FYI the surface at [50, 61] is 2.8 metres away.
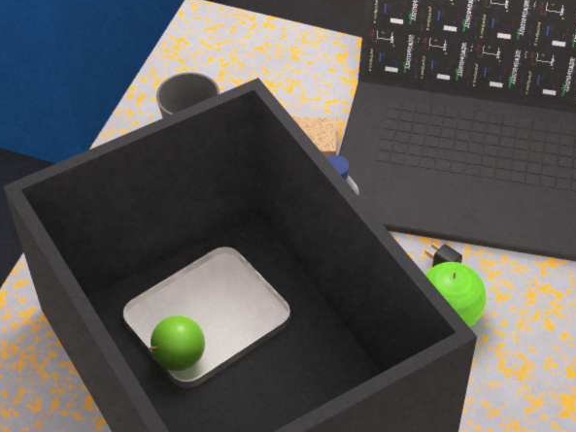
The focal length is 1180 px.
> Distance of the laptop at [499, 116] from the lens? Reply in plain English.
It's 1.97 metres away.
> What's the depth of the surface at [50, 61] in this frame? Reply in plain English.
The depth is 2.8 metres.
